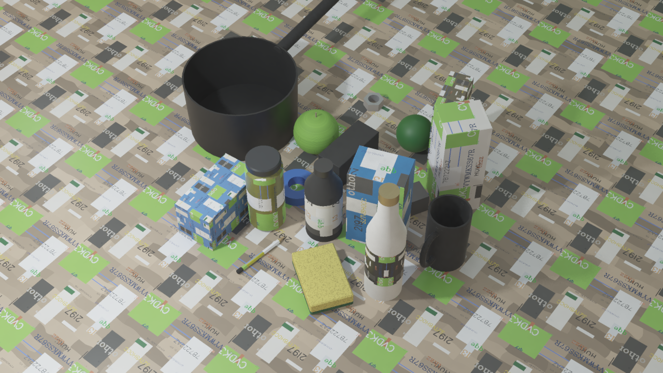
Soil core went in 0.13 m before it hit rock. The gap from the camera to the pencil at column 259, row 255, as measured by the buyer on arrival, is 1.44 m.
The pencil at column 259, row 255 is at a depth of 1.44 m.
